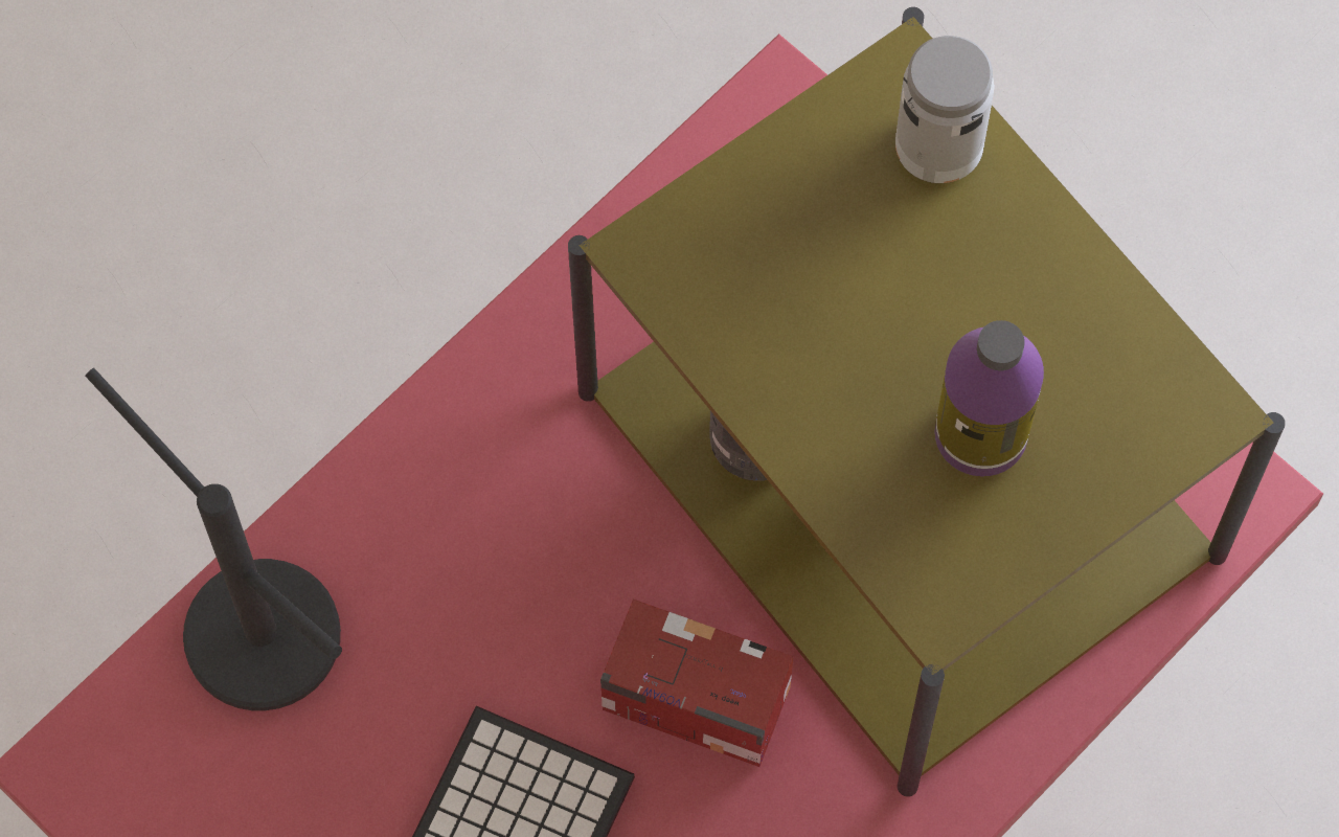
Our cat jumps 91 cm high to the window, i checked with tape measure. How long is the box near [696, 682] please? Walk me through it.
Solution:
Depth ≈ 250.2 cm
Opposite edges: (612, 652), (779, 712)
Span in the image = √((779 − 612)² + (712 − 652)²) = 177 px
Focal length ≈ 3430 px
Real span = depth × span in the image ÷ focal length = 250.2 × 177 ÷ 3430 = 12.9 cm
